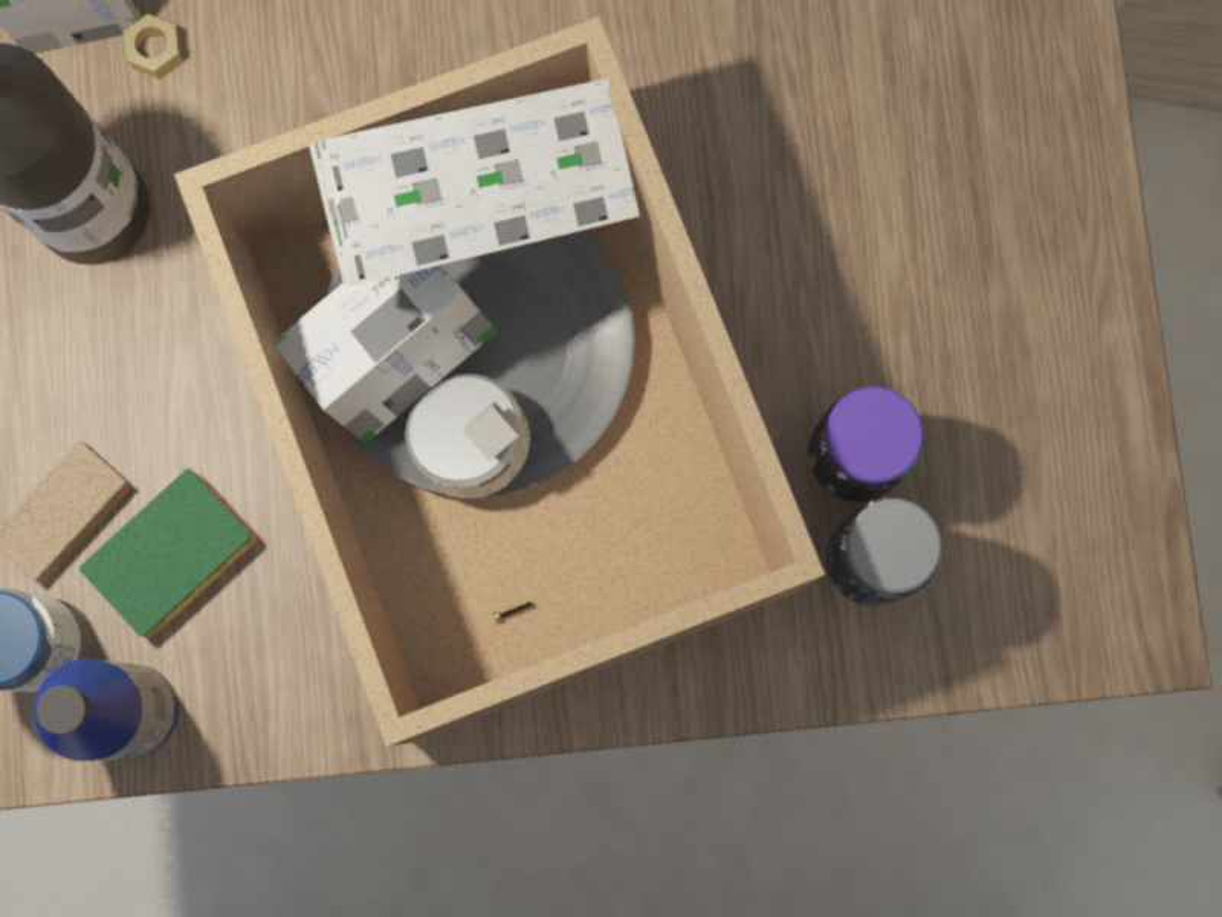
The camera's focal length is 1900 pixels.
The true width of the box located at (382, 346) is 0.12 m.
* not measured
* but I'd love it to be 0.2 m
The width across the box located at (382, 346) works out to 0.12 m.
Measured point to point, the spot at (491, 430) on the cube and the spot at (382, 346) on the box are 0.09 m apart.
